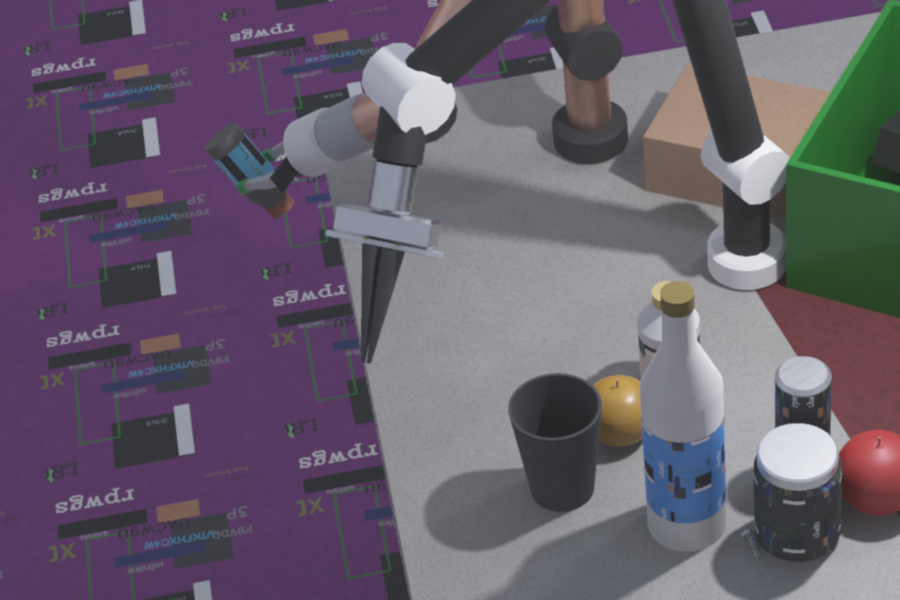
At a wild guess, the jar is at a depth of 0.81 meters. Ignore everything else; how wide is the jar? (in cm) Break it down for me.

Distance from the camera: about 223.4 cm
Edge pixels: (754, 492), (840, 492)
Size in the image = 840 - 754 = 86 px
Focal length: about 2420 px
True size = distance from the camera * size in the image / focal length = 223.4 * 86 / 2420 = 7.9 cm
